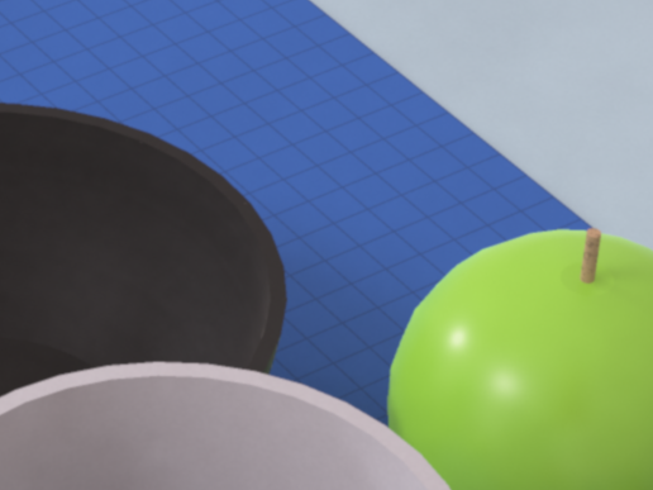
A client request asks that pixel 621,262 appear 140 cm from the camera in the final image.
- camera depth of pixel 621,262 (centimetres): 53.7
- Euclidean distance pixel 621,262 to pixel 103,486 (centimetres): 12.5
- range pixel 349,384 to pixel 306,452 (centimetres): 15.2
